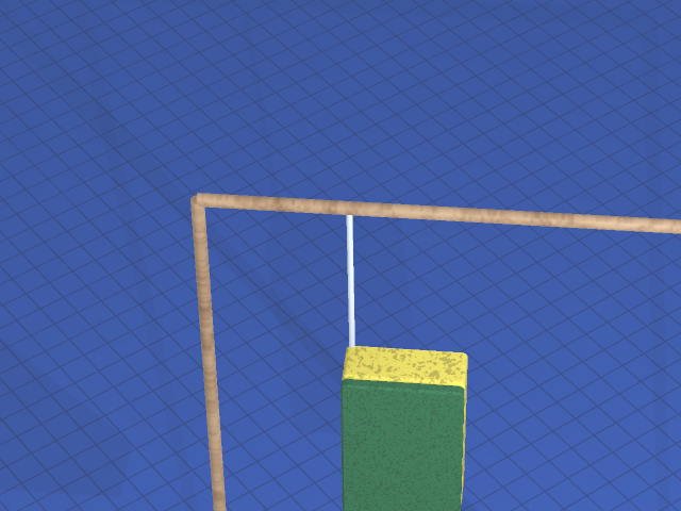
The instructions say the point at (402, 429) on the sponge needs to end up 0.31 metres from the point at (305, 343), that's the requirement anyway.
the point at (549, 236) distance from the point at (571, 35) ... 0.21 metres
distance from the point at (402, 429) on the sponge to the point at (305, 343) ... 0.4 metres
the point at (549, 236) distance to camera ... 1.73 metres
